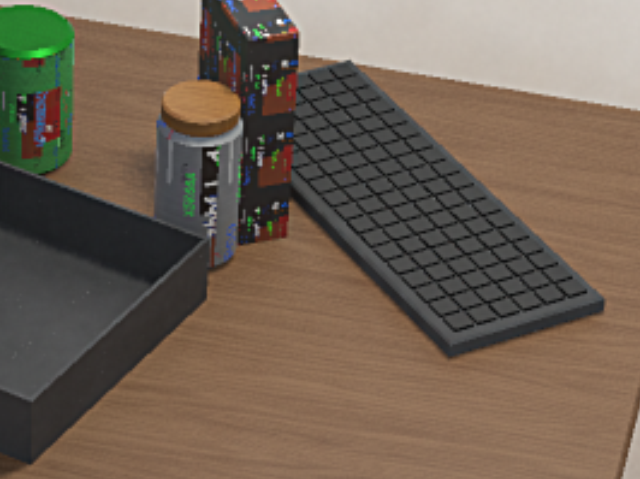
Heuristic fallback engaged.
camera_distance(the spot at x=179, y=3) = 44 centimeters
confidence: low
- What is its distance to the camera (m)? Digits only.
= 3
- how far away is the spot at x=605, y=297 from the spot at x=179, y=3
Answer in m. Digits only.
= 0.59
